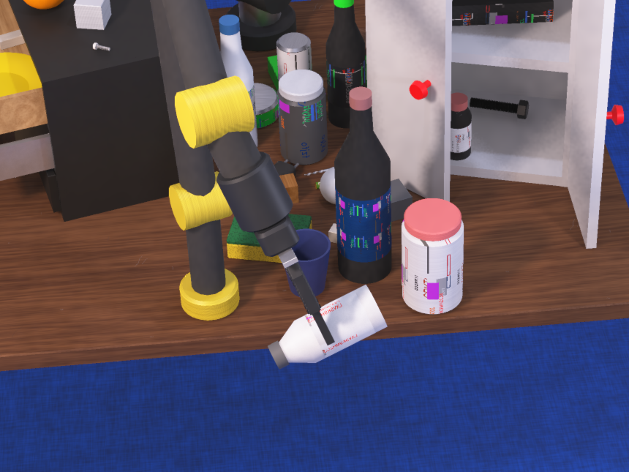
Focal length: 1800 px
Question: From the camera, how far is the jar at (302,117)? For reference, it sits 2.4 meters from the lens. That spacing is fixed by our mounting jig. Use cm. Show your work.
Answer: Depth = 240.0 cm, as given
No estimate is needed, so the answer is 240.0 cm.
